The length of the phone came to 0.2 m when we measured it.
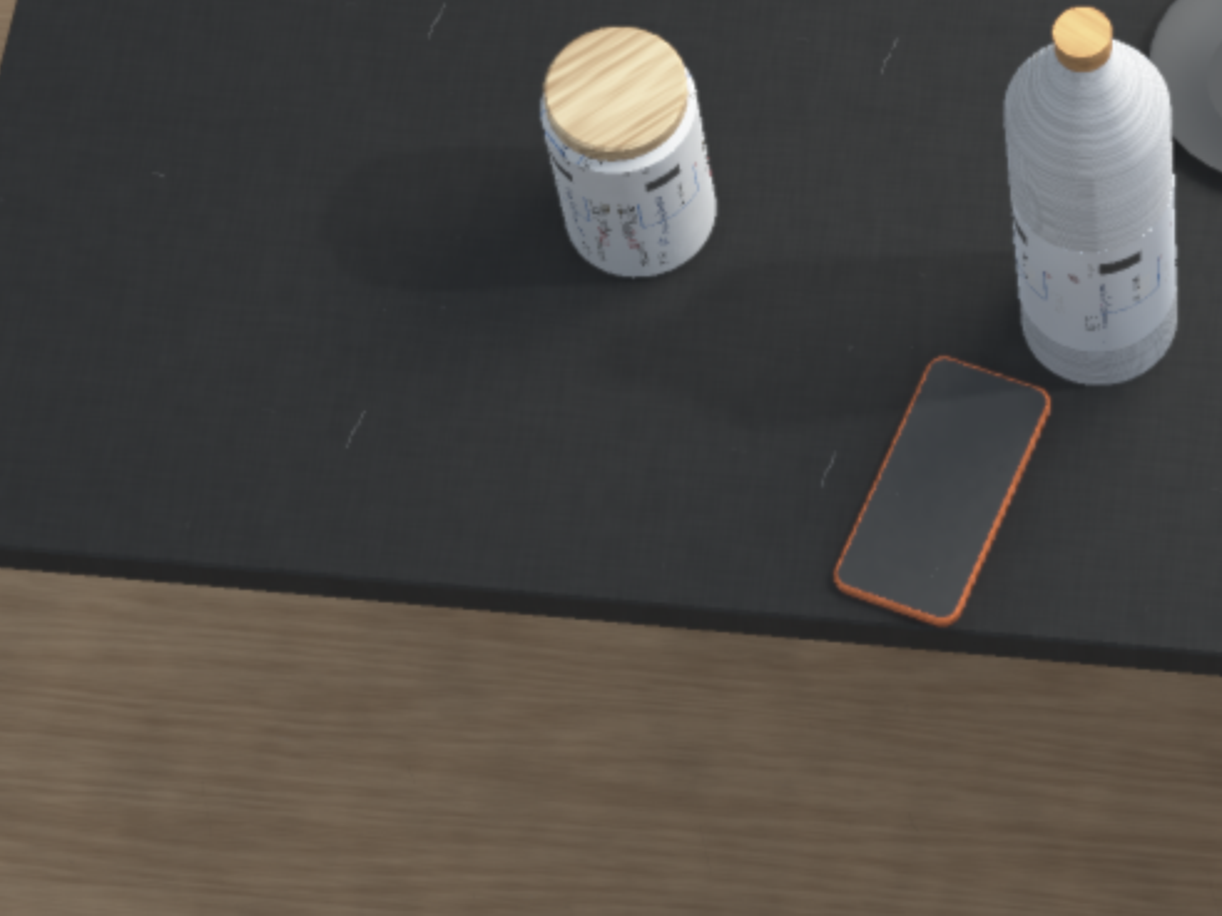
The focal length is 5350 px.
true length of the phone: 0.2 m
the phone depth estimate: 3.94 m
